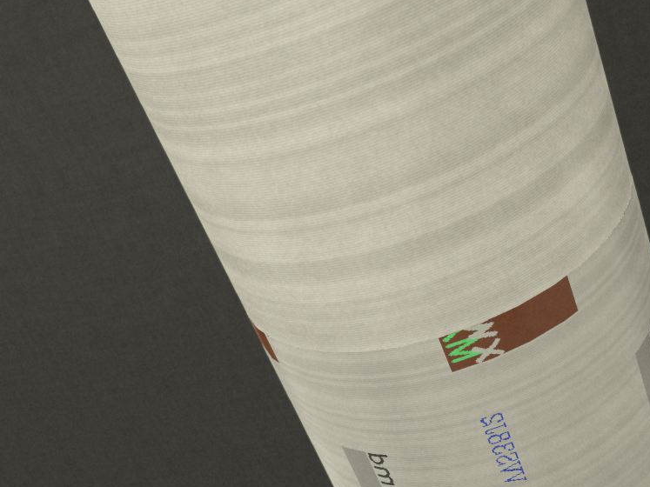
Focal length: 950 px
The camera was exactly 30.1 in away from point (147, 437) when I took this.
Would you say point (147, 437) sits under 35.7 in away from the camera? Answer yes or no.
yes
